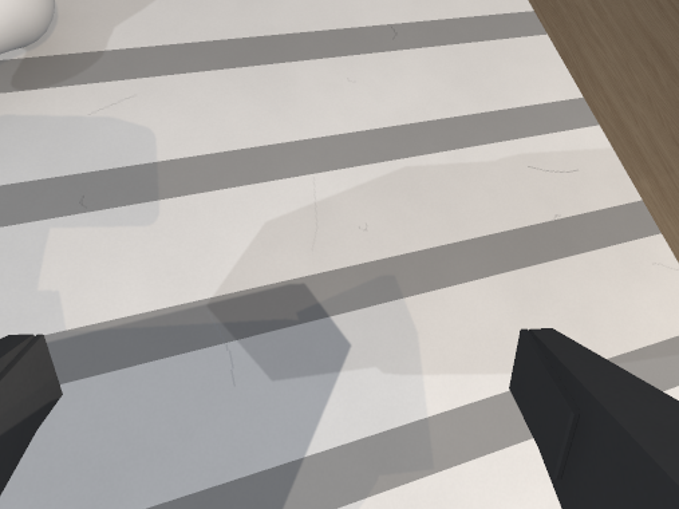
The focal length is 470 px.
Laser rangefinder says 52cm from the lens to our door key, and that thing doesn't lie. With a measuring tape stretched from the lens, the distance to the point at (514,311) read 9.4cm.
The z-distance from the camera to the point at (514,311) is 9.4cm.
